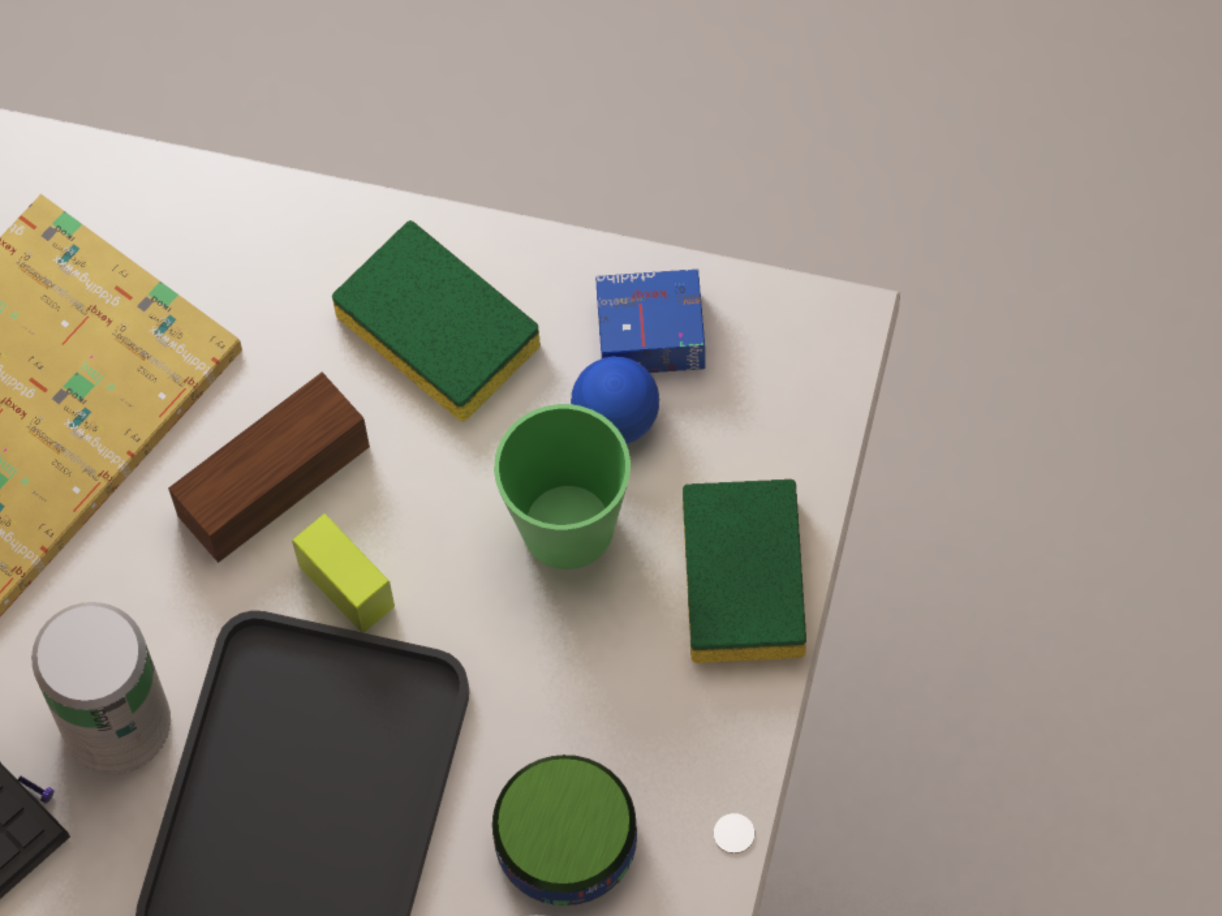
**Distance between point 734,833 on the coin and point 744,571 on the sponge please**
16 centimetres.

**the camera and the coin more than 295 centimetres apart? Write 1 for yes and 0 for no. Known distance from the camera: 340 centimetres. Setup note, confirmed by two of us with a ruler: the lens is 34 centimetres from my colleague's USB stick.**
1.

